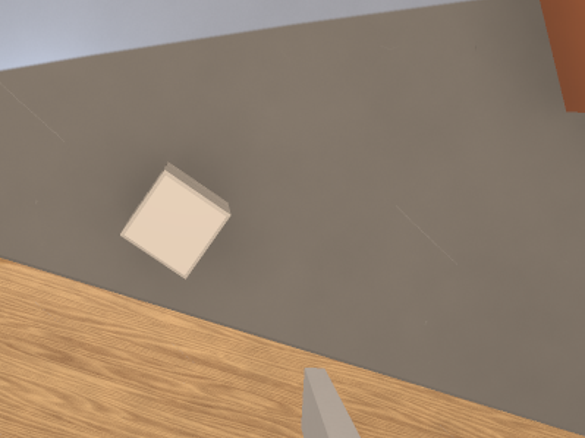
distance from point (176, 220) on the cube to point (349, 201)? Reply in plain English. About 8 centimetres apart.
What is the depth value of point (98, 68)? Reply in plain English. Point (98, 68) sits about 24.5 centimetres away.
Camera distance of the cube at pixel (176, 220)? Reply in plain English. It's roughly 23.2 centimetres from the lens.
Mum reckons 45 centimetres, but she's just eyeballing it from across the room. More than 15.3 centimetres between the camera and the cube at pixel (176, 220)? yes
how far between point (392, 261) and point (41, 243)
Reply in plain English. The distance is about 15.3 centimetres.
